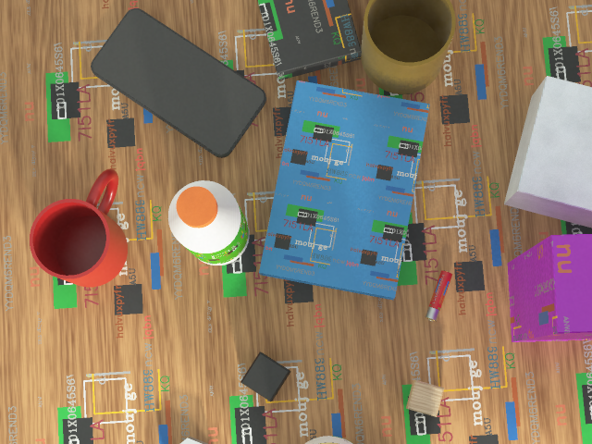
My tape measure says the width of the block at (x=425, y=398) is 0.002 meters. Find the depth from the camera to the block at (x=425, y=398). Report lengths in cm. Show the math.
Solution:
0.002 meters can't be right, so I'll go by the picture.
True size ≈ 2.6 cm
Edges: (410, 394), (439, 402)
Size in pixels = √((439 - 410)² + (402 - 394)²) = 30 px
Focal length ≈ 1120 px
Depth = focal length × true size / size in pixels = 1120 × 2.6 / 30 = 97.1 cm
